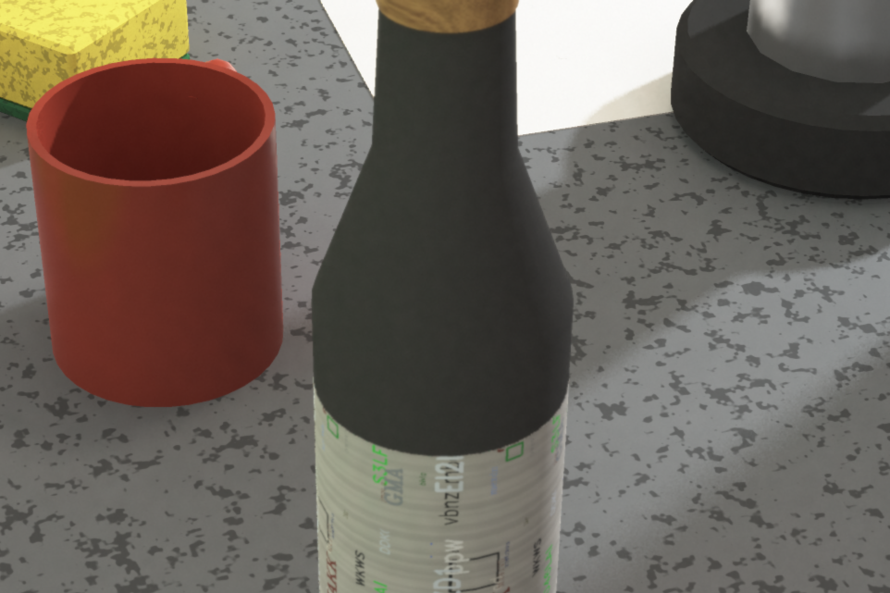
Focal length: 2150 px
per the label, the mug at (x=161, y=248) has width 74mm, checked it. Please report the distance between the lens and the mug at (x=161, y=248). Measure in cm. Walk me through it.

Real span ≈ 7.4 cm (given)
Opposite edges: (39, 237), (278, 227)
Span in pixels = √((278 − 39)² + (237 − 227)²) = 239 px
Depth = focal length × real span / span in pixels = 2150 × 7.4 / 239 = 66.6 cm
